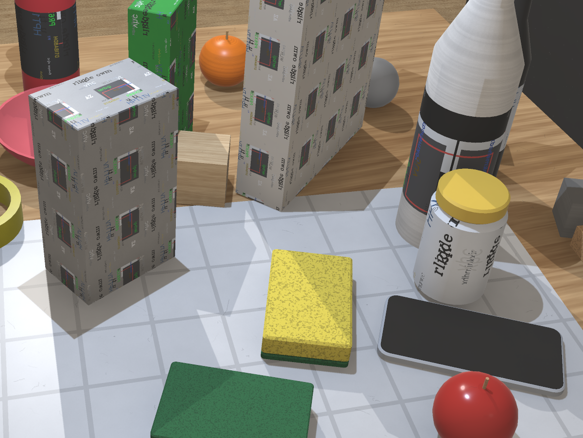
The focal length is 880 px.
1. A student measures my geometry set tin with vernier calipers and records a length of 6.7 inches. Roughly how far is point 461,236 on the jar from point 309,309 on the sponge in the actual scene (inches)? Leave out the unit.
5.4
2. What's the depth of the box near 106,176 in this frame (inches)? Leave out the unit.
26.2
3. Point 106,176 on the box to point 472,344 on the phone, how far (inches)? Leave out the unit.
12.7
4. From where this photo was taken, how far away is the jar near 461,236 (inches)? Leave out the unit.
28.2
